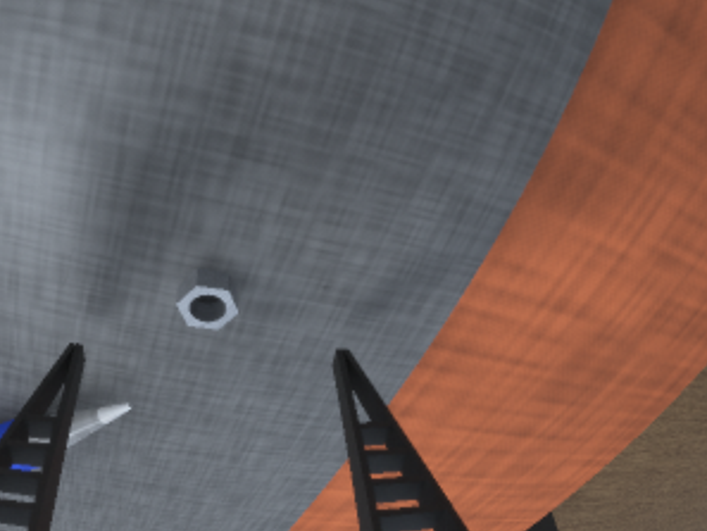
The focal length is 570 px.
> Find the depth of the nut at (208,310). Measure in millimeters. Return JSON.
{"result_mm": 135}
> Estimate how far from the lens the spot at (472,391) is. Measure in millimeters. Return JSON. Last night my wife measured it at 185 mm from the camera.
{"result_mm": 185}
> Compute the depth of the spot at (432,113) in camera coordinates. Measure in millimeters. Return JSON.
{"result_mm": 117}
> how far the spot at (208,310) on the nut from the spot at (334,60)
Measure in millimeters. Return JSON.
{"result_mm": 67}
